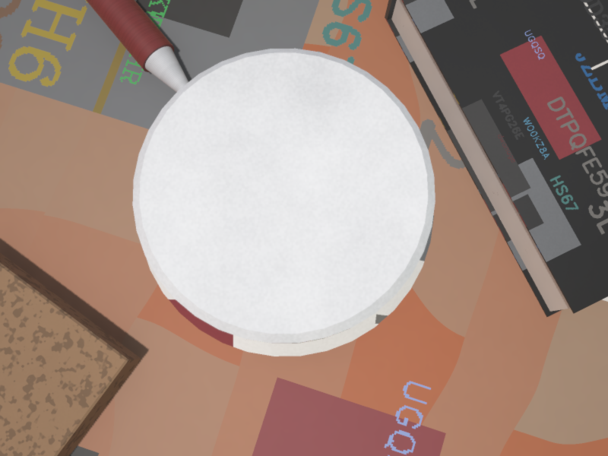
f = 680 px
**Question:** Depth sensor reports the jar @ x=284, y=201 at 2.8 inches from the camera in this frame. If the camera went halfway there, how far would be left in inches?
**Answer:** That would be 1.4 inches.

